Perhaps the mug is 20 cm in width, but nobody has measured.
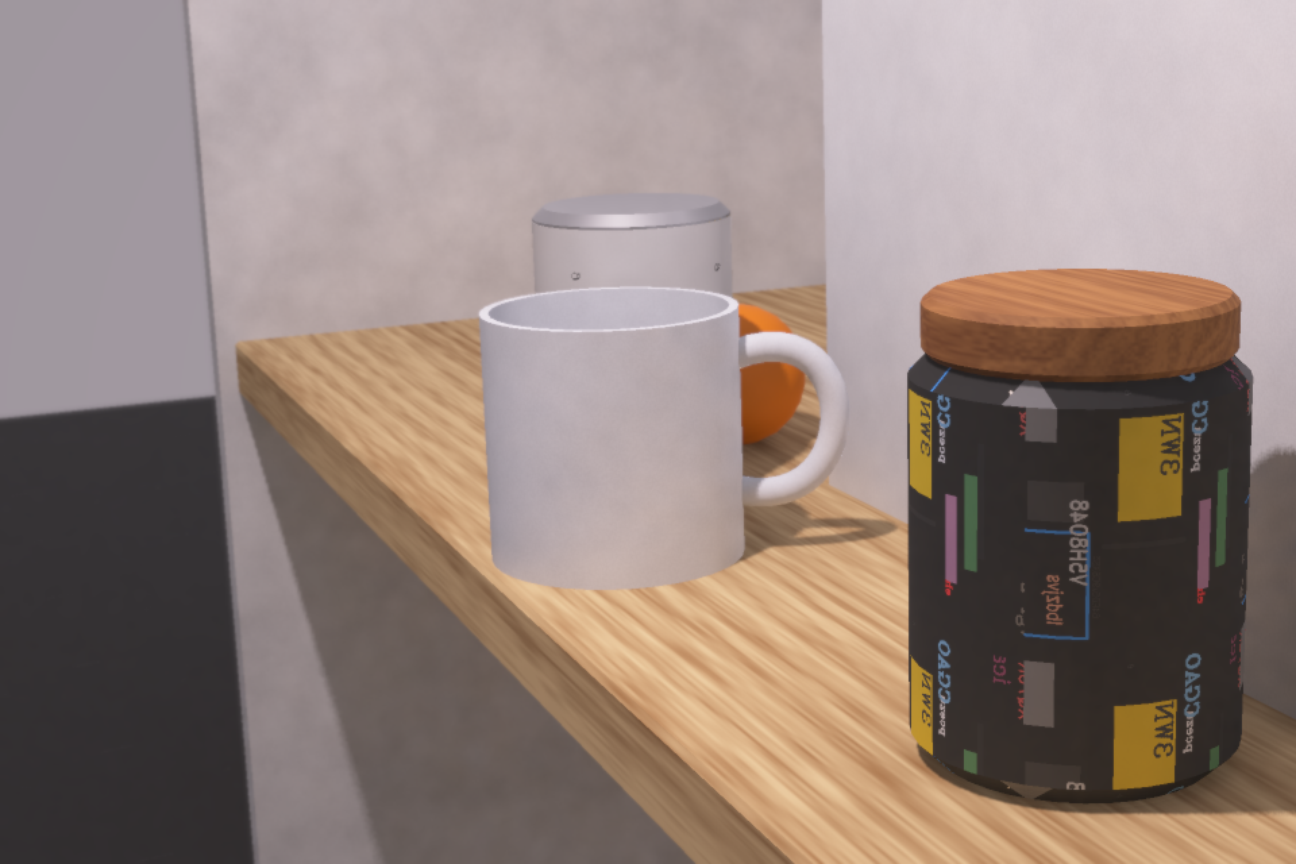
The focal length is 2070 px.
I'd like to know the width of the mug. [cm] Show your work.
Depth ≈ 69.1 cm
Edge pixels: (487, 445), (848, 425)
Size in the image = √((848 − 487)² + (445 − 425)²) = 362 px
Physical size = depth × size in the image ÷ focal length = 69.1 × 362 ÷ 2070 = 12.1 cm
